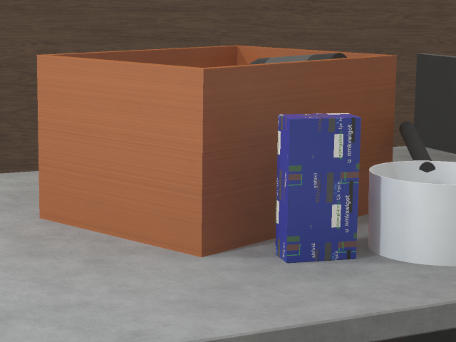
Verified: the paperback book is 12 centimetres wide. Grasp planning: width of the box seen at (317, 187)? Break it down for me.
Depth: about 123.6 cm
Edge pixels: (276, 187), (357, 189)
Apparent span = sqrt((357 - 276)^2 + (189 - 187)^2) = 81 px
Focal length: about 1070 px
True span = depth * apparent span / focal length = 123.6 * 81 / 1070 = 9.4 cm
